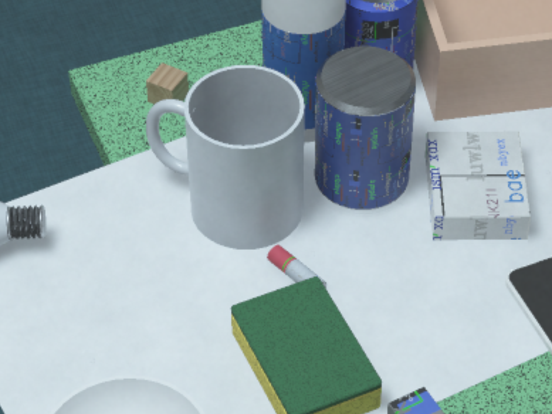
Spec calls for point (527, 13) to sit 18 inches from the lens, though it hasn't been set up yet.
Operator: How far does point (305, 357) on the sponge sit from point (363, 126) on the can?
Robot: I get 7.1 inches.
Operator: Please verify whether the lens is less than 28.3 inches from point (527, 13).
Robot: no
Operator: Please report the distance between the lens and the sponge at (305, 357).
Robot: It's roughly 46.2 inches from the lens.
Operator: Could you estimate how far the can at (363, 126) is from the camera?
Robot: I'd estimate 48.7 inches.
